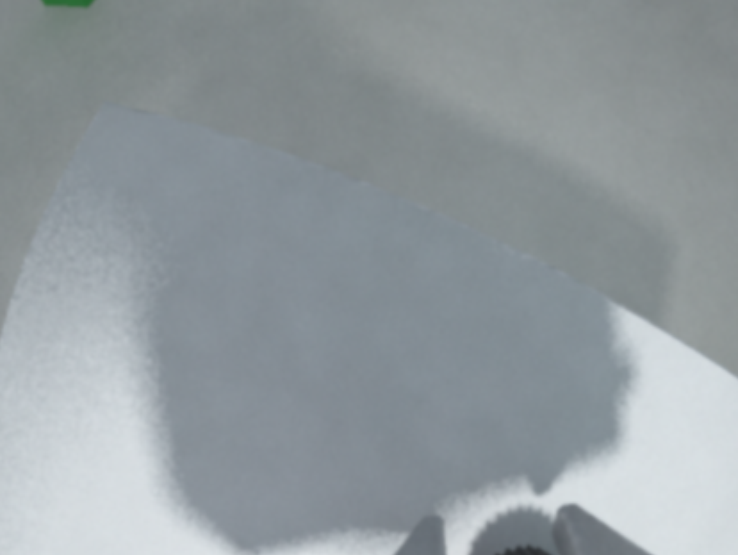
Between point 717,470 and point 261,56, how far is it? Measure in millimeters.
1056
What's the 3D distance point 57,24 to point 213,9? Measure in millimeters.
488
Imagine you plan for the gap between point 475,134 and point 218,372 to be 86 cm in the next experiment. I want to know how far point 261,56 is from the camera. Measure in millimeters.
902
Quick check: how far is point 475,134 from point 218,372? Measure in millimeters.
927
